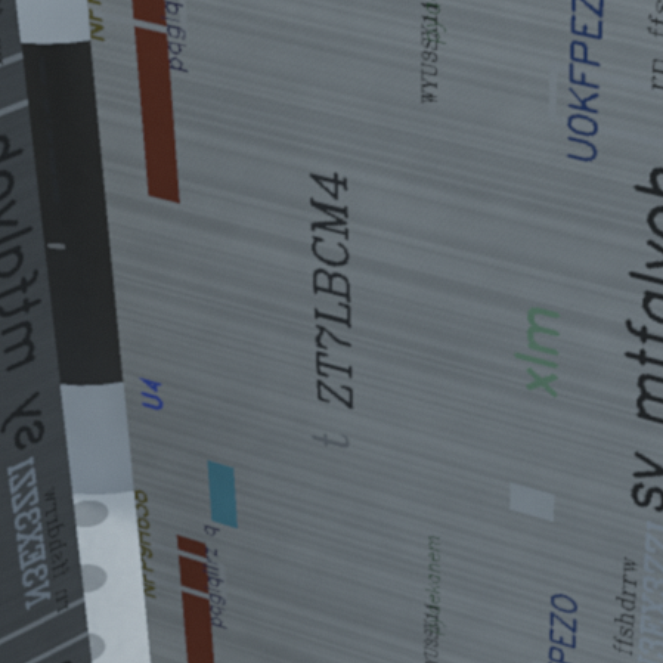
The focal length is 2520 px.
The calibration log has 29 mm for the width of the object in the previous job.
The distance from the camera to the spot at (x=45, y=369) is 519 mm.
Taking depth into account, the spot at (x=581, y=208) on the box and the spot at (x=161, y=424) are 140 mm apart.
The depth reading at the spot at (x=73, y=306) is 700 mm.
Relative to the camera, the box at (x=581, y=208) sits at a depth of 521 mm.
